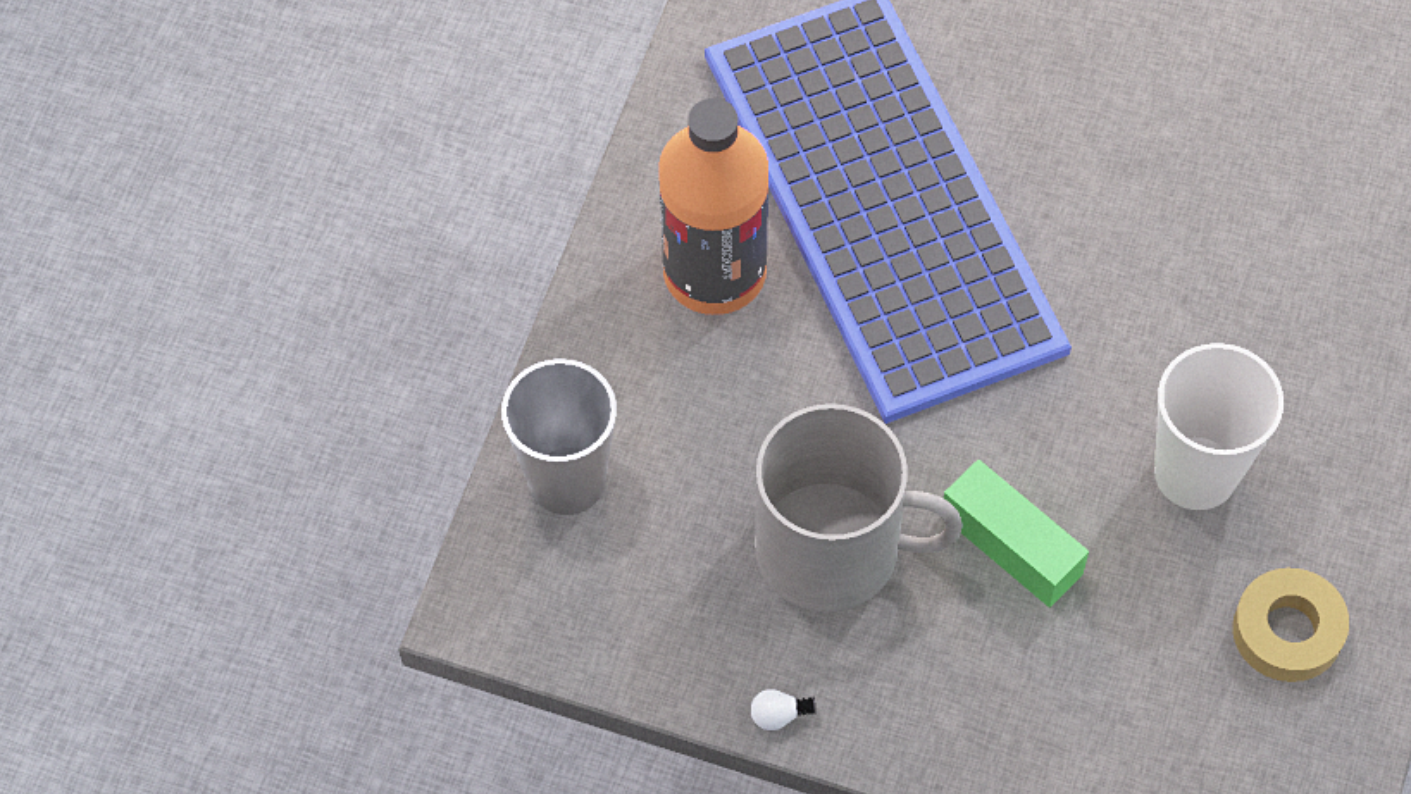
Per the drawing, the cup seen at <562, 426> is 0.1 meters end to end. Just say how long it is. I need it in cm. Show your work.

True size ≈ 10.0 cm (from the question)
So the length is 10.0 cm.
